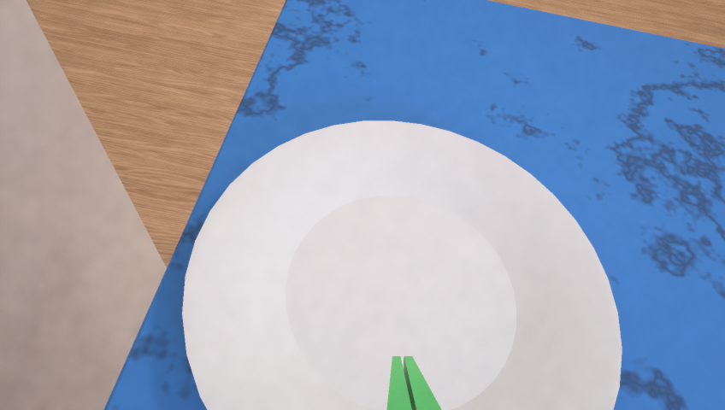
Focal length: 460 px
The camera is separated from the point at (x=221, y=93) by 135.2 centimeters.
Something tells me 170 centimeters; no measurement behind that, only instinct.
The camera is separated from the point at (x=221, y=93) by 135.2 centimeters.
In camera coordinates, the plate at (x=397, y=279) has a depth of 23.4 centimeters.
